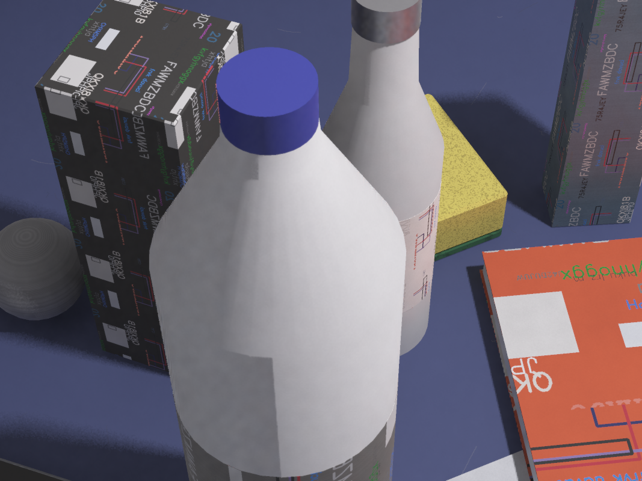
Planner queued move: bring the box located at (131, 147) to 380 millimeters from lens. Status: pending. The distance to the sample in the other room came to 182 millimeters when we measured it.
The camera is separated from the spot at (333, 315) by 393 millimeters.
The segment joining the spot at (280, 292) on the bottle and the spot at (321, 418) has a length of 63 millimeters.
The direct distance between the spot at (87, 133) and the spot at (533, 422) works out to 266 millimeters.
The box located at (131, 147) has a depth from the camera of 536 millimeters.
